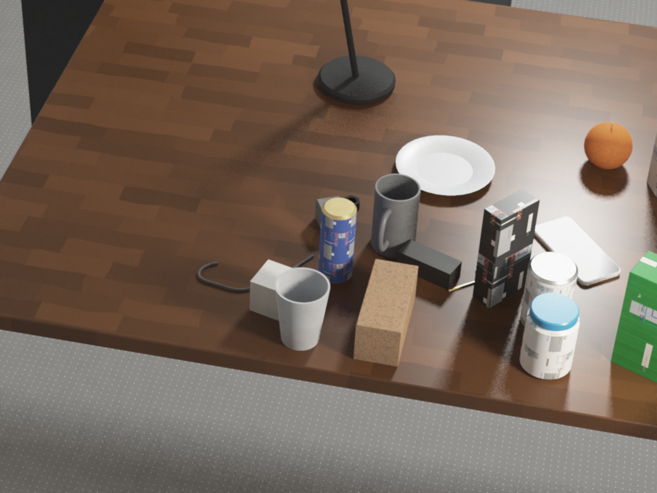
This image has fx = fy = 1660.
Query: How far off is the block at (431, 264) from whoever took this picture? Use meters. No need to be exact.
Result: About 2.6 m.
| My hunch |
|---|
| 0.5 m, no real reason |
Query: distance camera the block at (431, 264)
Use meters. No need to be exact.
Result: Its depth is about 2.6 m.
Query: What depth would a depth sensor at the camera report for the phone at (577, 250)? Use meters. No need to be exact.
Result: Roughly 2.6 m from the viewpoint.
